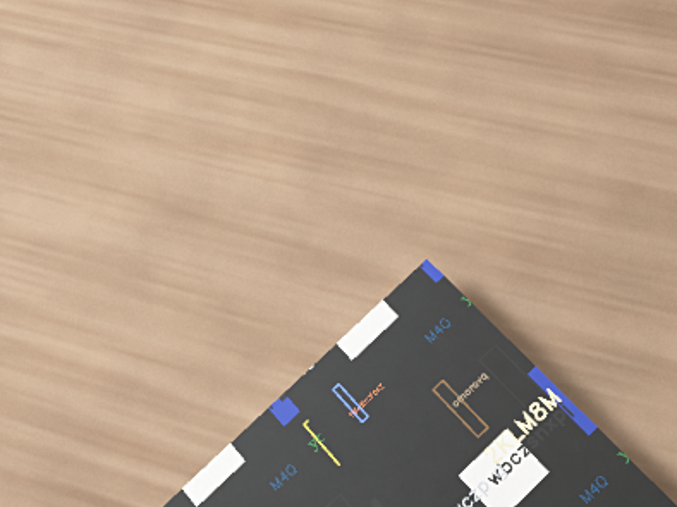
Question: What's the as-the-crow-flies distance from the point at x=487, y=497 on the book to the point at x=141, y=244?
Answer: 16.3cm

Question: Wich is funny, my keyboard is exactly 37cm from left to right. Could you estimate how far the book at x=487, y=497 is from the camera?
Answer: 20cm

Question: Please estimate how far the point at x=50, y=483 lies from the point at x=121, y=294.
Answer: 7.4cm

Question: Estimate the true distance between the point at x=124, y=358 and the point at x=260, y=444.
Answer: 6.9cm

